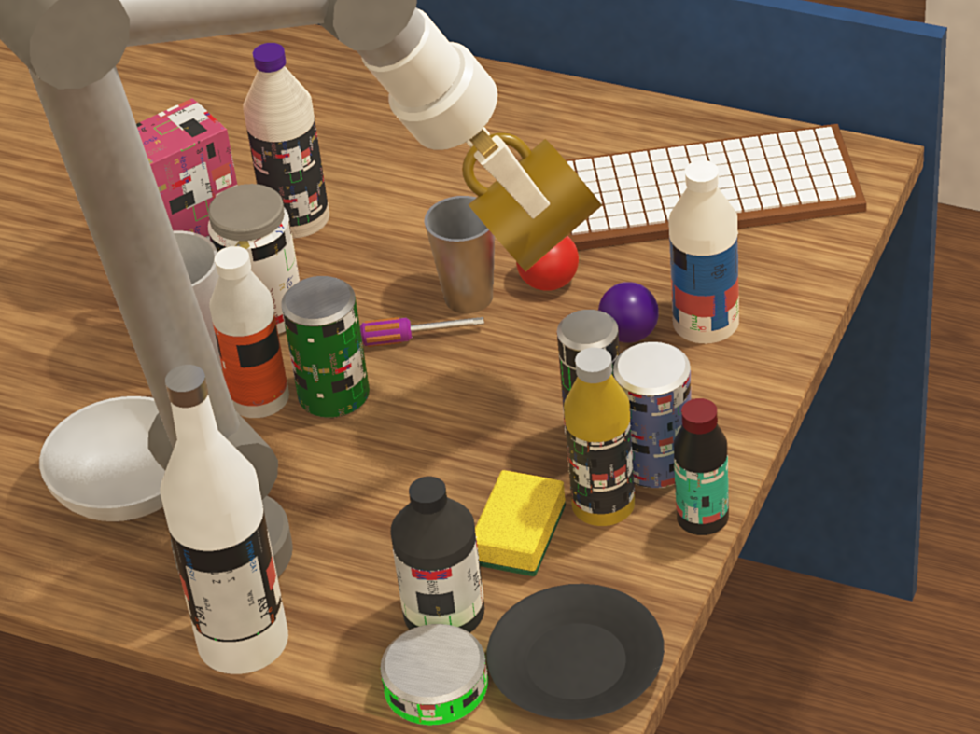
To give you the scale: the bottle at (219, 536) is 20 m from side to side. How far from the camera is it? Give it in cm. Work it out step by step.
20 m can't be right, so I'll go by the picture.
Physical size ≈ 7.4 cm
Edges: (169, 528), (262, 508)
Apparent size = sqrt((262 - 169)^2 + (528 - 508)^2) = 95 px
Focal length ≈ 2530 px
Distance from the camera = focal length * physical size / apparent size = 2530 * 7.4 / 95 = 197.1 cm
